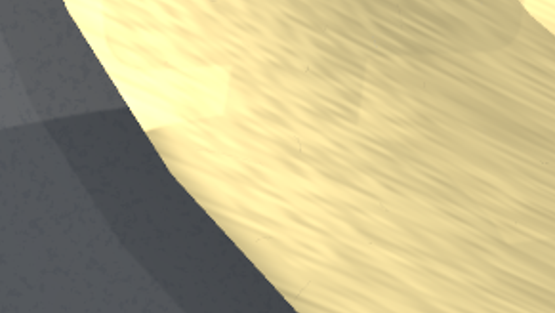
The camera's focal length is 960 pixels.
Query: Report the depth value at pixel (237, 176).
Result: ~0.118 m
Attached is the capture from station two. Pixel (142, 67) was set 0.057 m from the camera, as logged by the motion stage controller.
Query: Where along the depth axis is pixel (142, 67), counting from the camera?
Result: 0.057 m
